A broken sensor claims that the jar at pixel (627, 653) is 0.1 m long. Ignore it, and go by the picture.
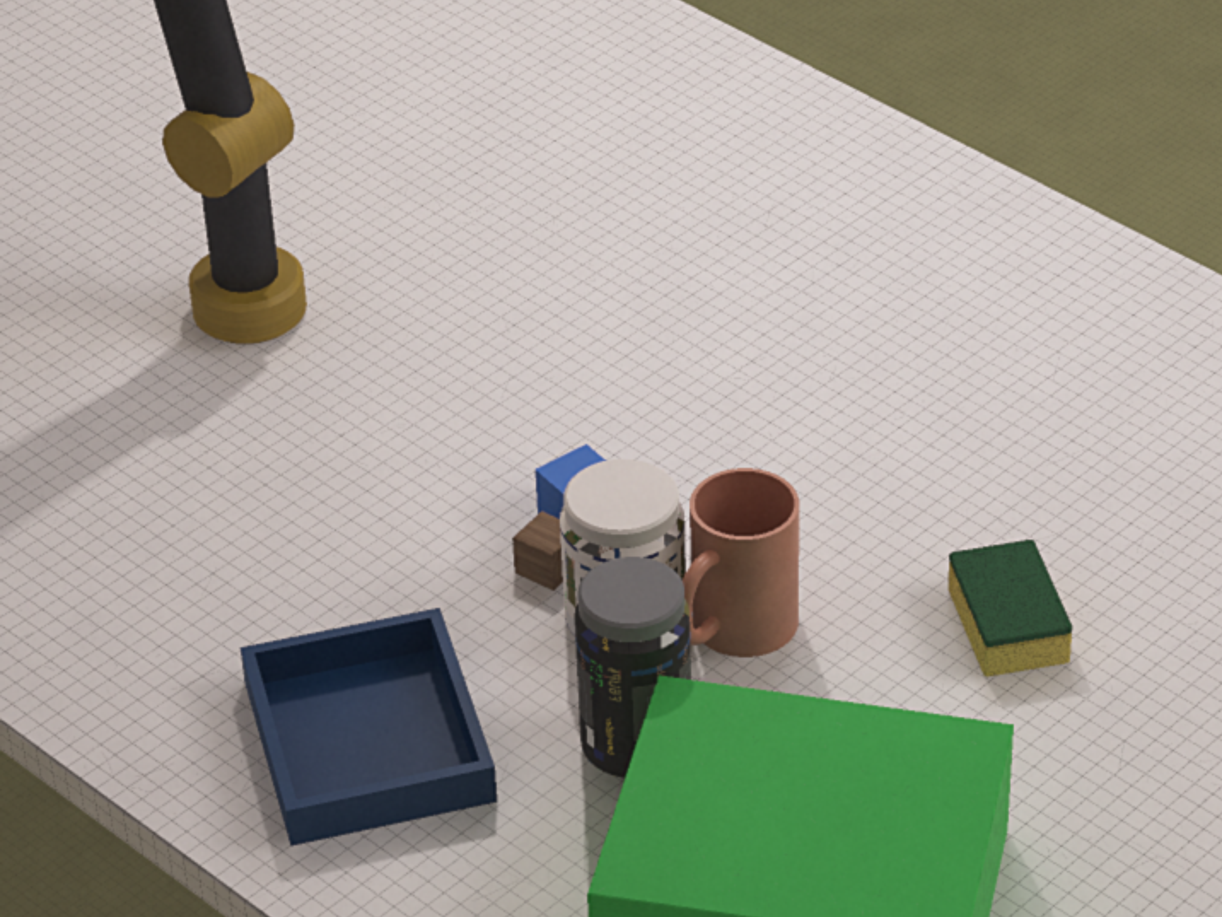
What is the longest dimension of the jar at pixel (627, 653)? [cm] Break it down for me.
Depth ≈ 217.4 cm
Edges: (633, 557), (633, 755)
Apparent size = 755 − 557 = 198 px
Focal length ≈ 3650 px
Physical size = depth × apparent size / focal length = 217.4 × 198 / 3650 = 11.8 cm
